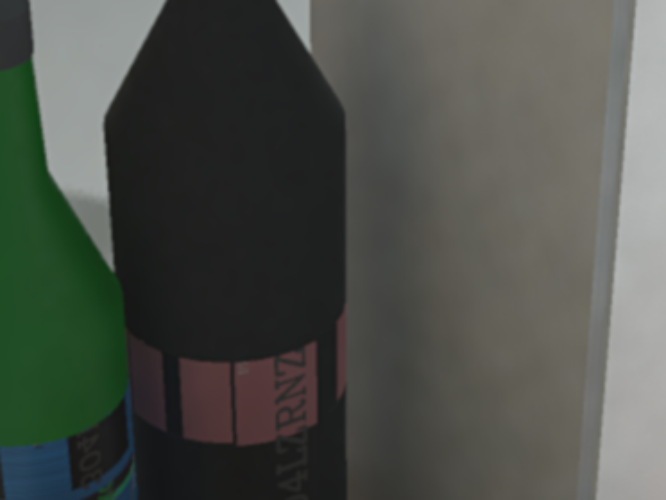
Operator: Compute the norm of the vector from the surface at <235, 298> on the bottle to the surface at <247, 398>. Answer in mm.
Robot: 45 millimeters.
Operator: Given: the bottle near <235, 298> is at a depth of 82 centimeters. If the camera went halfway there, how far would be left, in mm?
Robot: 410 millimeters.
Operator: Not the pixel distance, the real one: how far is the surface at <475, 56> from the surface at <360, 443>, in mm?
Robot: 262 millimeters.
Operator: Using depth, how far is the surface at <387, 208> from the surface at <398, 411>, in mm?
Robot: 99 millimeters.
